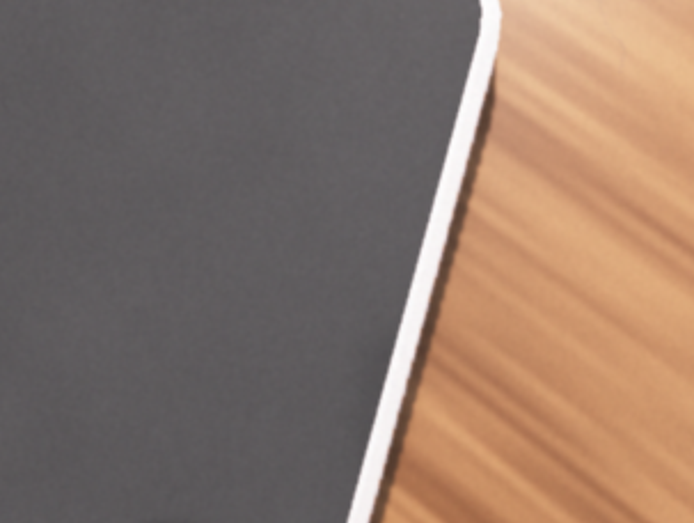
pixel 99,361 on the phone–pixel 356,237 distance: 0.035 m
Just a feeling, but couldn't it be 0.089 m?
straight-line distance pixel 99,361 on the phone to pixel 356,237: 0.035 m
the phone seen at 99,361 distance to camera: 0.11 m
